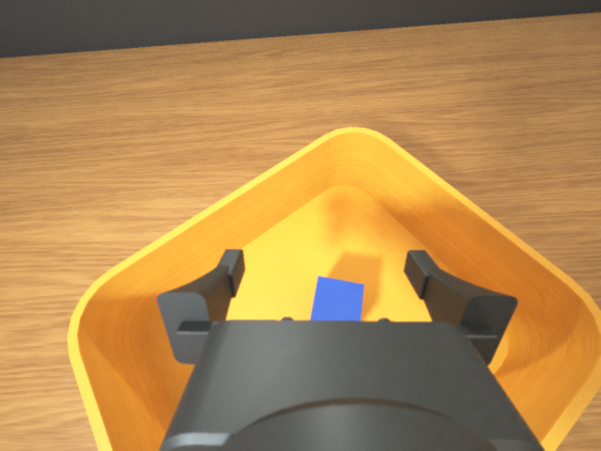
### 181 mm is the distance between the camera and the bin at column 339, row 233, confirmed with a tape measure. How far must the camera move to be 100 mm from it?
81 mm

